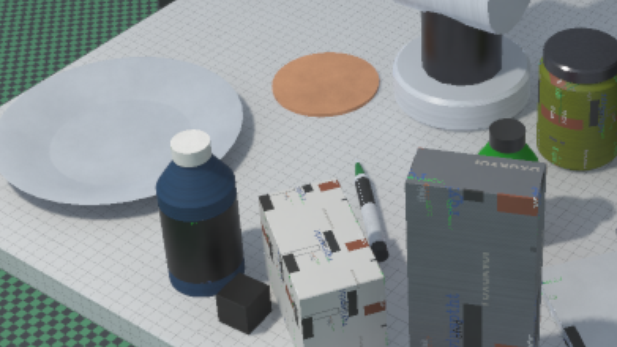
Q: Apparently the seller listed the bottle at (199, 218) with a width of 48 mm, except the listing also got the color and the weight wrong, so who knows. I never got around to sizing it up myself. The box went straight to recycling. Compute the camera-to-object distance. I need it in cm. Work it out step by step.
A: Real size ≈ 6.0 cm
Edge pixels: (160, 219), (238, 207)
Size in pixels = √((238 - 160)² + (219 - 207)²) = 79 px
Focal length ≈ 1360 px
Distance from the camera = focal length × real size / size in pixels = 1360 × 6.0 / 79 = 103.3 cm
